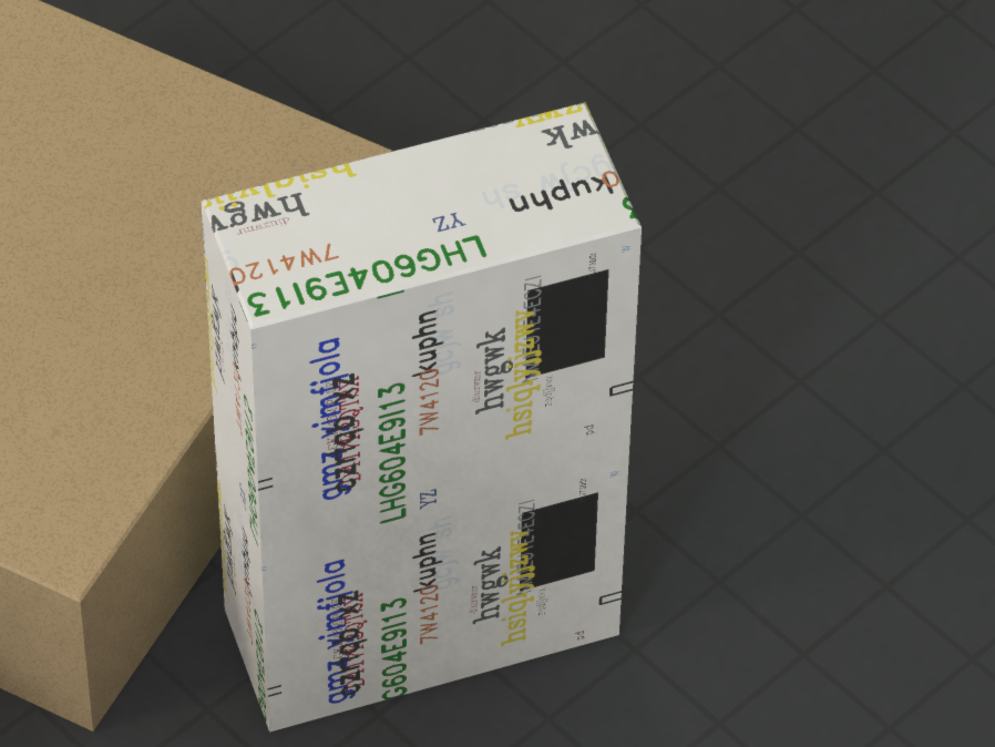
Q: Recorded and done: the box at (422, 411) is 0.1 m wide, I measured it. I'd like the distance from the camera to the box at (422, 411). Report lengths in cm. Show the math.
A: Actual size ≈ 10.0 cm (from the question)
Edges: (218, 470), (633, 364)
Size in pixels = √((633 − 218)² + (470 − 364)²) = 428 px
Focal length ≈ 5100 px
Distance from the camera = focal length × actual size ÷ size in pixels = 5100 × 10.0 ÷ 428 = 119.2 cm
